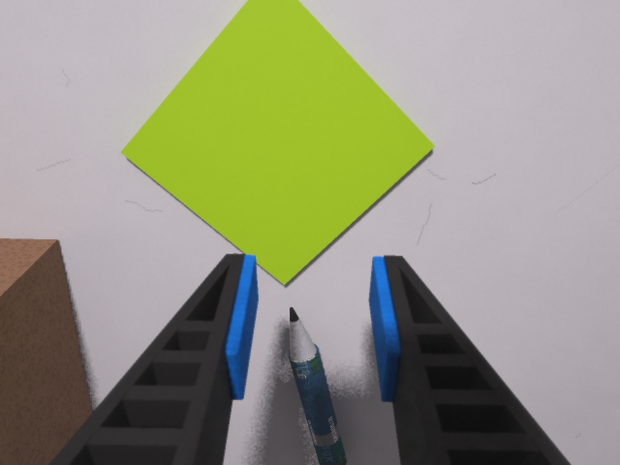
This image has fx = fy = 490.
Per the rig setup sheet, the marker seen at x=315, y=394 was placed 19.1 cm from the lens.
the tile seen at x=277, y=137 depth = 15.6 cm.
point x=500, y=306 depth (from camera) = 19.1 cm.
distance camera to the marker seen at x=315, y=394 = 19.1 cm.
